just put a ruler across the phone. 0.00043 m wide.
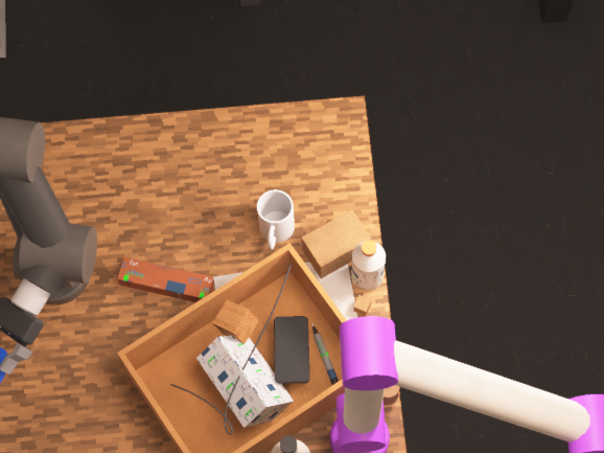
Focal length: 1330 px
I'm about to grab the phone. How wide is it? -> 0.00043 m can't be right. It looks like about 0.07 m.
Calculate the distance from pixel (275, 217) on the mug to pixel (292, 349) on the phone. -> Roughly 0.31 m.
